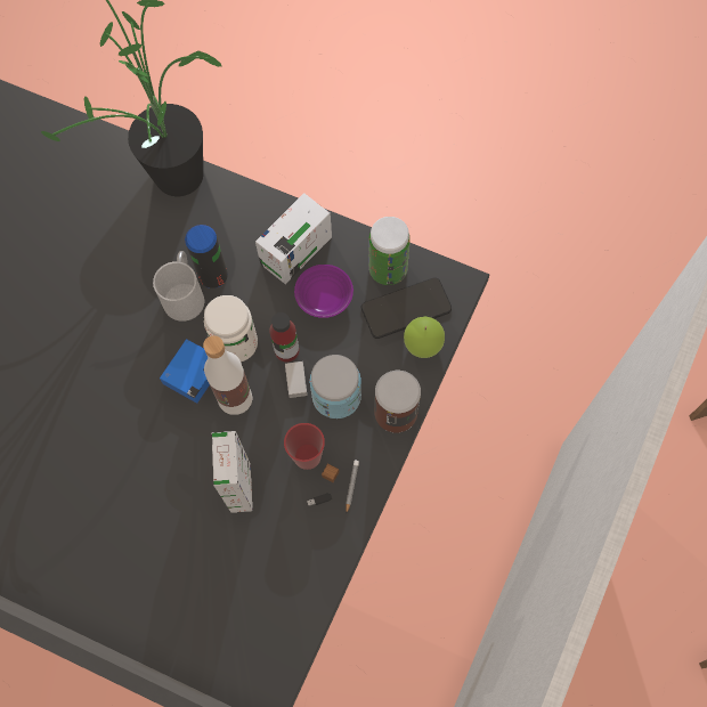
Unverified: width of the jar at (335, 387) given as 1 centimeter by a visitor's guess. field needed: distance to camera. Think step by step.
Physical size ≈ 8.2 cm
Opposite edges: (310, 386), (360, 386)
Size in pixels = 360 - 310 = 50 px
Focal length ≈ 900 px
Depth = focal length · physical size / size in pixels = 900 · 8.2 / 50 = 147.6 cm
